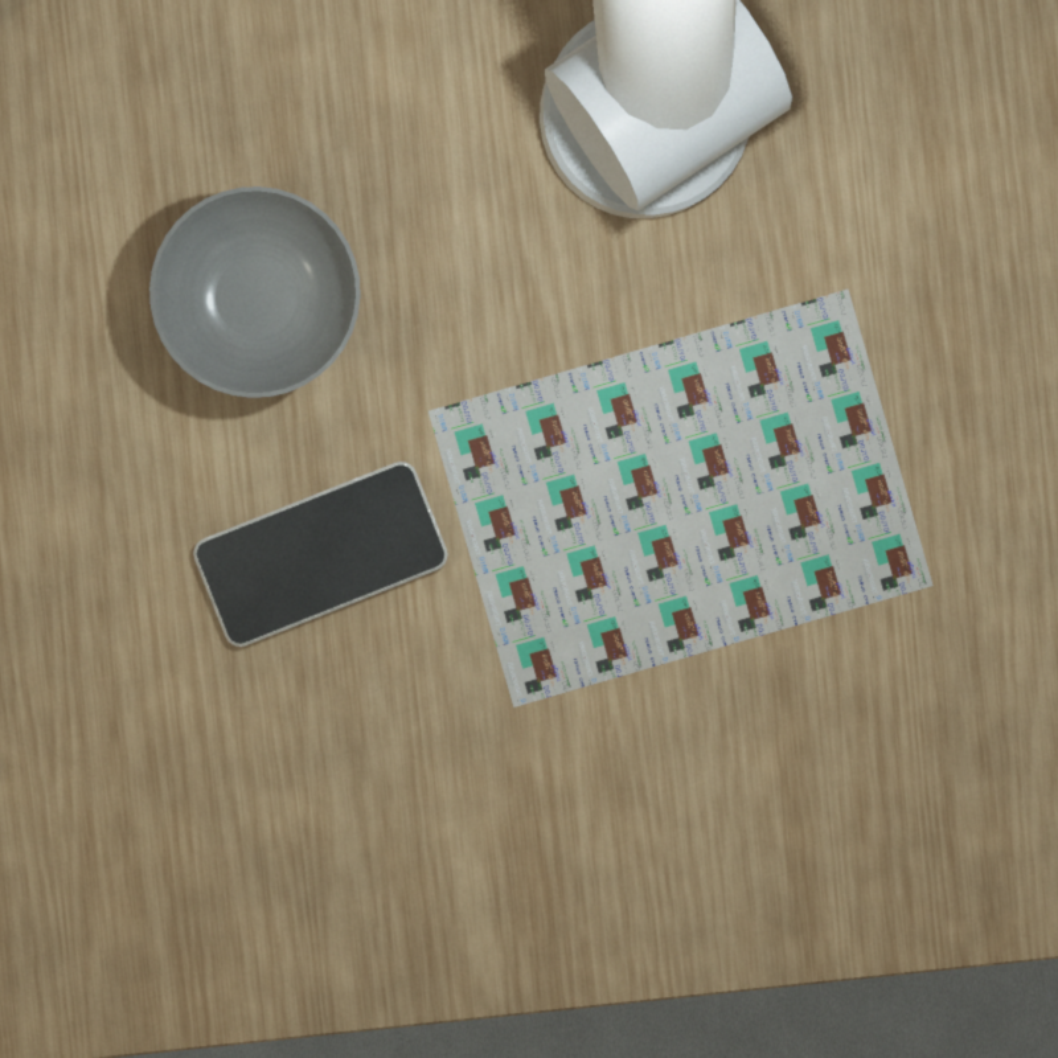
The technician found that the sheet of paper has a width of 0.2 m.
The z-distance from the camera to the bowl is 1.8 m.
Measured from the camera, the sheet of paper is 1.8 m away.
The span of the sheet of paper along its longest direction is 0.3 m.
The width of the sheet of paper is 0.2 m.
